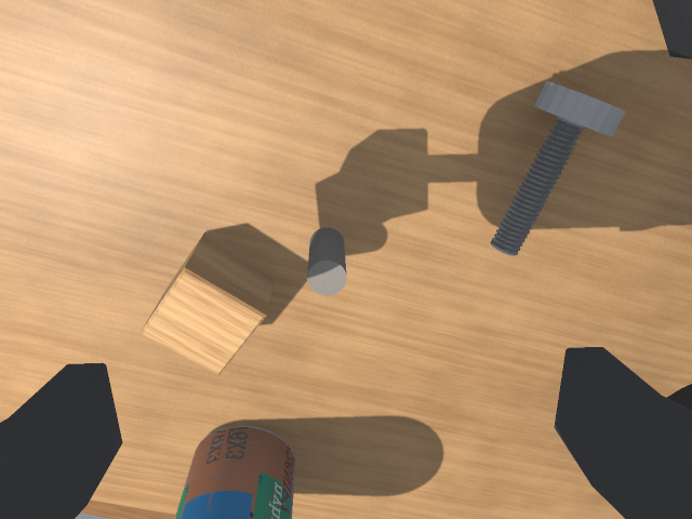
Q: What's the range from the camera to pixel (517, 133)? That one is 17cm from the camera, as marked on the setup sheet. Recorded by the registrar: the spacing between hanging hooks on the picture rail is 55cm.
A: Depth: 17cm.
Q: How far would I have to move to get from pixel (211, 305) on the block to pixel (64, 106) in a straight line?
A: 8cm
